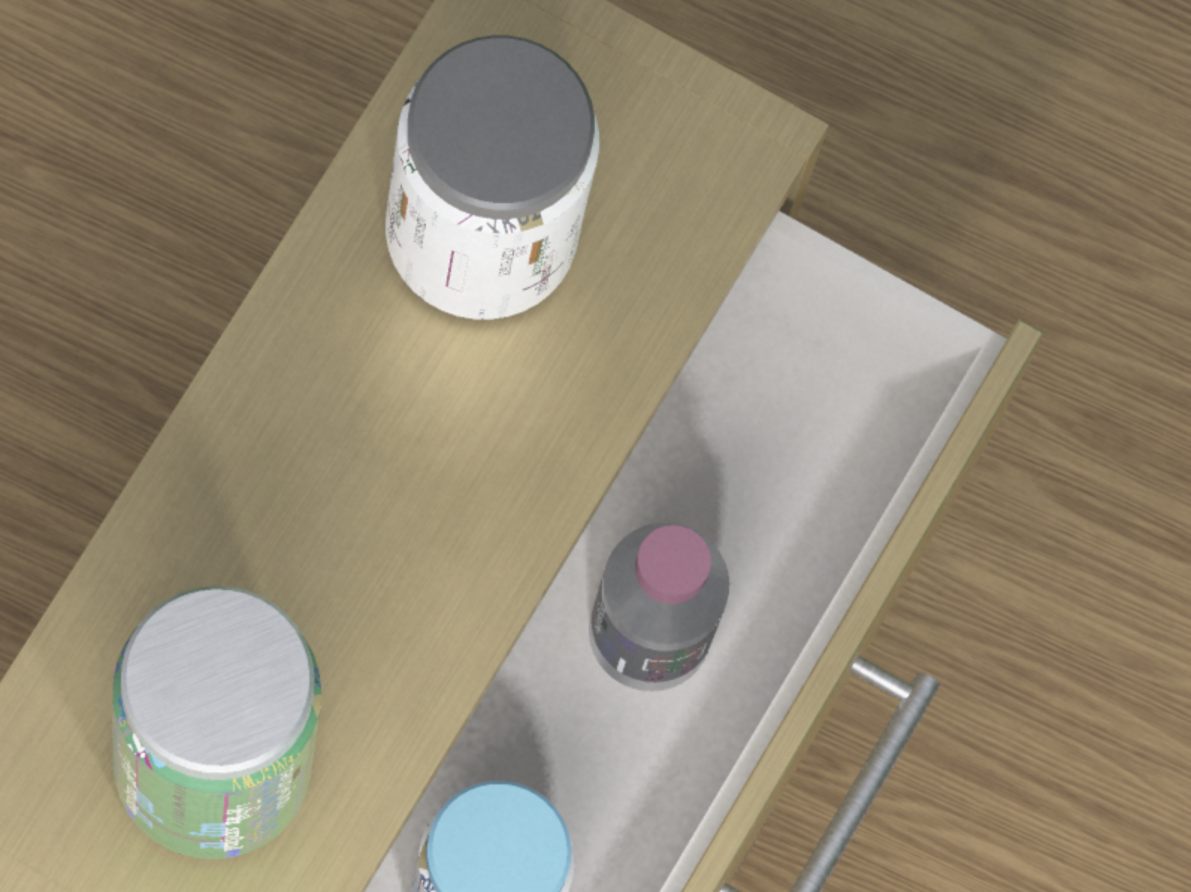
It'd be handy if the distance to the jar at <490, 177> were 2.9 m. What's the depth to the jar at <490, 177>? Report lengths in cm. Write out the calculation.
Real size ≈ 7.7 cm
Opposite edges: (395, 157), (588, 196)
Size in the image = sqrt((588 - 395)^2 + (196 - 157)^2) = 197 px
Focal length ≈ 5490 px
Depth = focal length * real size / size in the image = 5490 * 7.7 / 197 = 214.6 cm
